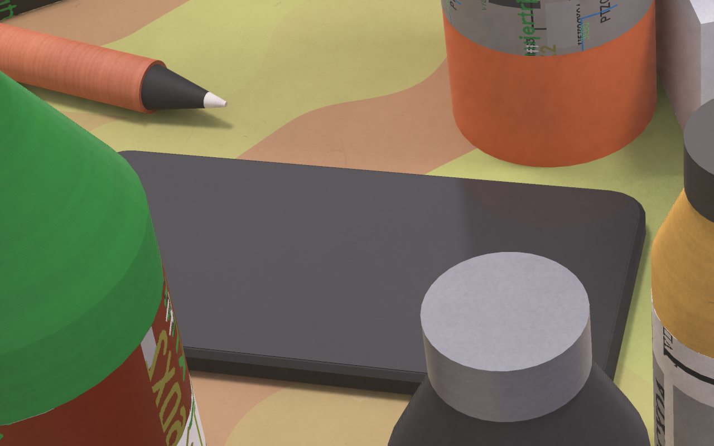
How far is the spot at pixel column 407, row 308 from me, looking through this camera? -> 536 mm
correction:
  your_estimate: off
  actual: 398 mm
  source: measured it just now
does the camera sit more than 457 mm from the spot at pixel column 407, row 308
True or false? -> False
